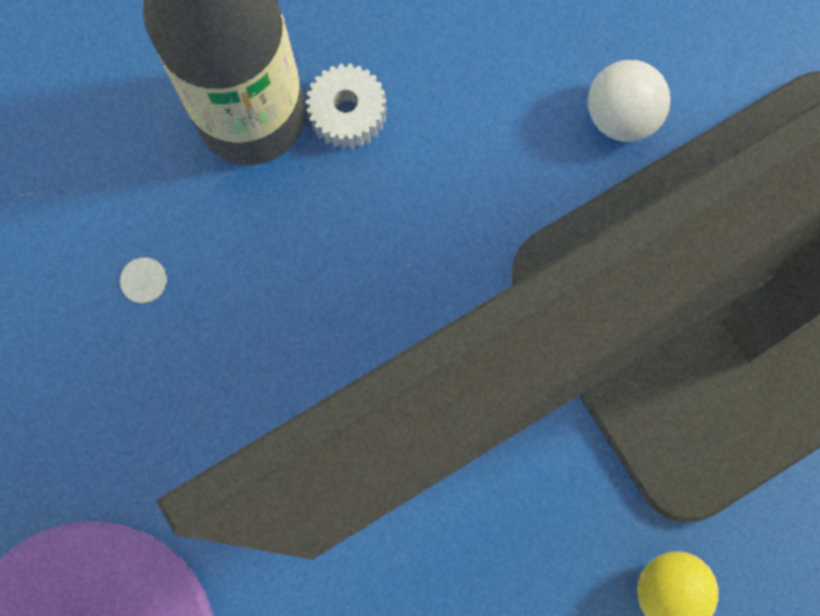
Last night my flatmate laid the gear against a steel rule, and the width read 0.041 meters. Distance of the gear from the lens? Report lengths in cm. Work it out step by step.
True span ≈ 4.1 cm (your figure)
Opposite edges: (308, 113), (385, 100)
Span in pixels = sqrt((385 - 308)^2 + (113 - 100)^2) = 78 px
Focal length ≈ 1330 px
Distance from the camera = focal length * true span / span in pixels = 1330 * 4.1 / 78 = 69.9 cm
